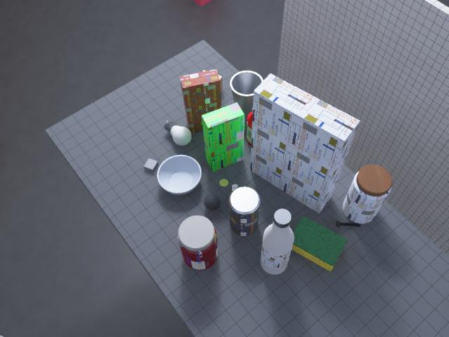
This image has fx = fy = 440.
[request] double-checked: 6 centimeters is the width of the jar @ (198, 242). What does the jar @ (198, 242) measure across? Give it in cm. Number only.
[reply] 6
